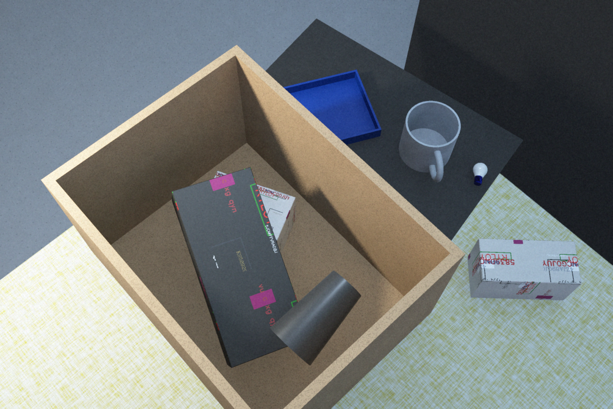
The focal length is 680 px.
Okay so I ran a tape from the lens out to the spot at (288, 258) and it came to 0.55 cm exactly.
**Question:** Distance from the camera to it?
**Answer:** Roughly 99 cm. The 0.55 cm figure must have the wrong number or unit.

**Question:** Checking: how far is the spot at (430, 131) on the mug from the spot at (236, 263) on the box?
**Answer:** Roughly 41.3 cm.

